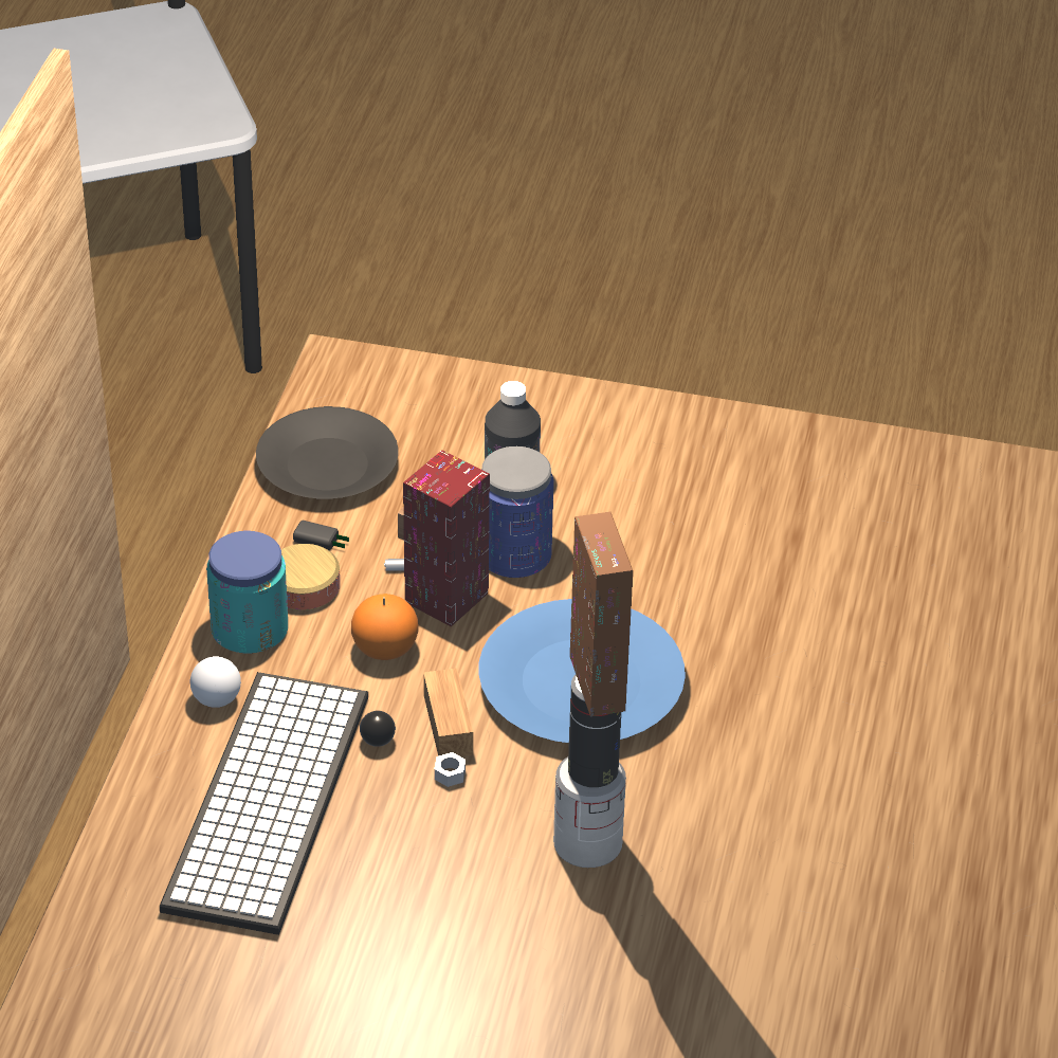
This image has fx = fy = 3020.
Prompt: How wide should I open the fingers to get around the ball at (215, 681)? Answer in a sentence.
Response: Edge to edge, the ball at (215, 681) spans 0.06 meters.

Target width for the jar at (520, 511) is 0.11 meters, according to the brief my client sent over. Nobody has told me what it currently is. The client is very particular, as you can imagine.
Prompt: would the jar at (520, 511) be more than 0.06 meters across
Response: yes

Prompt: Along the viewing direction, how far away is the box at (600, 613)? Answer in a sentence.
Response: The box at (600, 613) has a depth from the camera of 2.94 meters.

